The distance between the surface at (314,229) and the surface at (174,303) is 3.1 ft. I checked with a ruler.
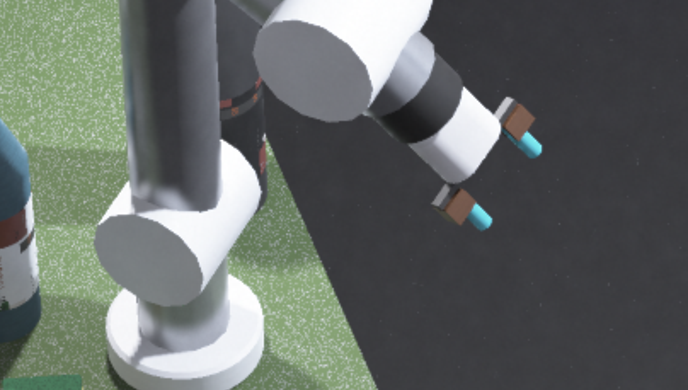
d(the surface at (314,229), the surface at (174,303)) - 3.1 ft.
